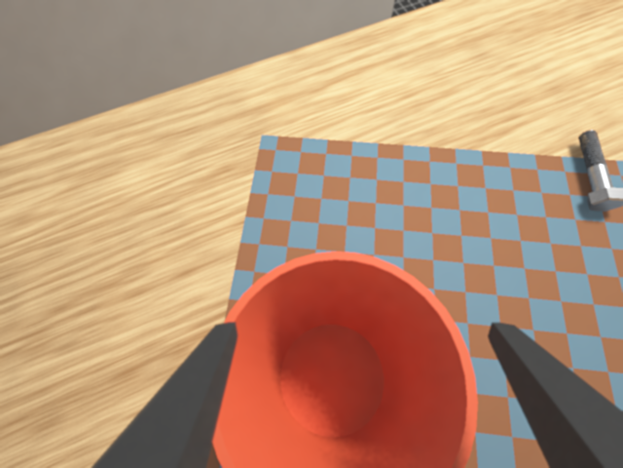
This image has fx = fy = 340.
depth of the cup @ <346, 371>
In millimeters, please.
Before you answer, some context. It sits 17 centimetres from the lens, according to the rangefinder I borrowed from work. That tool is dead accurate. It's 170 millimetres.
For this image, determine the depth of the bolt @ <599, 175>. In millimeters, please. It's 202 millimetres away.
